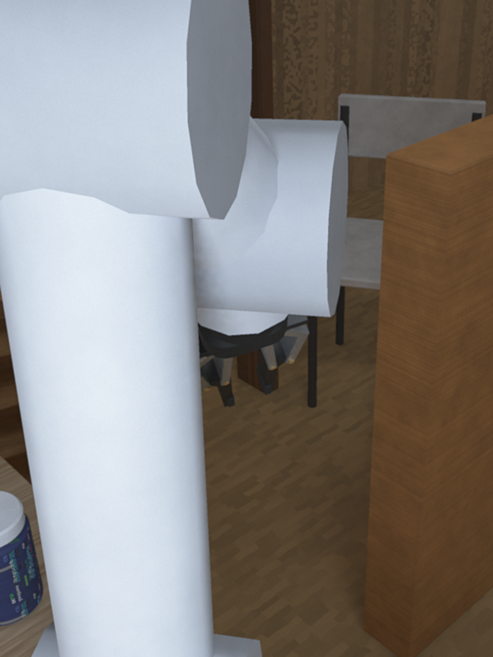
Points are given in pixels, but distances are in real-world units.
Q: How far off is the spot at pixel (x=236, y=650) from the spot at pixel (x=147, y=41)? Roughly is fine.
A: about 13 inches
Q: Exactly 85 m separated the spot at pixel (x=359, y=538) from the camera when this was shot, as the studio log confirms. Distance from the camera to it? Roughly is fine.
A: That 85 m doesn't fit this picture. I'd estimate 85 inches.
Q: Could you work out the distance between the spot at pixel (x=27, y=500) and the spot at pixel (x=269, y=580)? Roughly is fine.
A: about 49 inches
